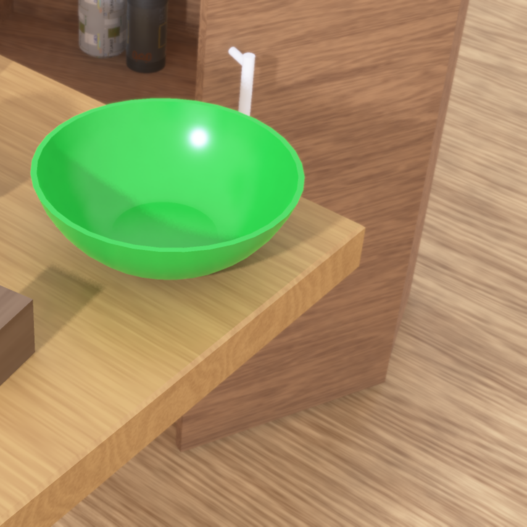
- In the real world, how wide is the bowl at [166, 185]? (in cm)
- Roughly 13 centimeters.
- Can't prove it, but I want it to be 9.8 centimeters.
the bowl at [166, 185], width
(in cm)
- Roughly 13 centimeters.
